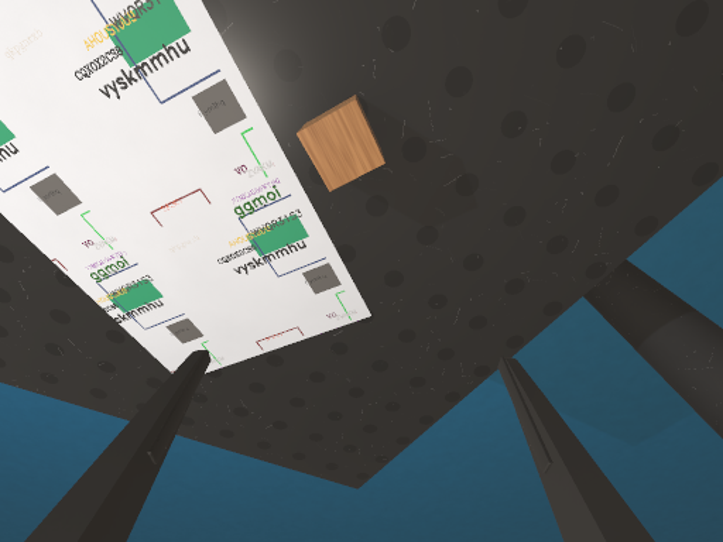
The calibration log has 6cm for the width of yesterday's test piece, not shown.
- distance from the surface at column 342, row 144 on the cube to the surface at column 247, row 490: 243cm
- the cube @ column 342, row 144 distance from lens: 19cm
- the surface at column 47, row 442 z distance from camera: 176cm
